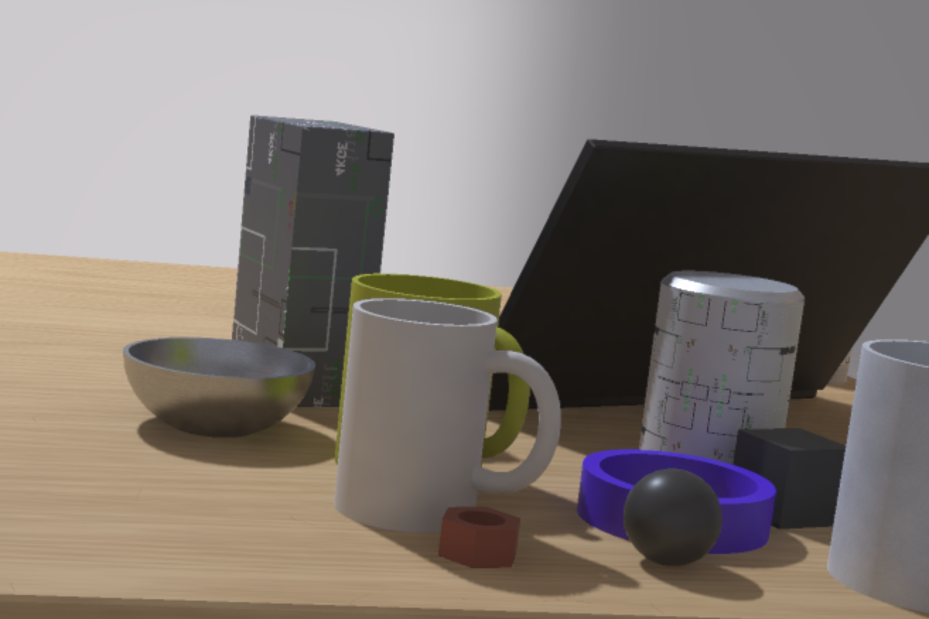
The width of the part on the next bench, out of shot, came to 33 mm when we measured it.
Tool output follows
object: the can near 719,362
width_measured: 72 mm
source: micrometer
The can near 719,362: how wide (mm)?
72 mm.
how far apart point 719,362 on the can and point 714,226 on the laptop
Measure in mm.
About 158 mm.
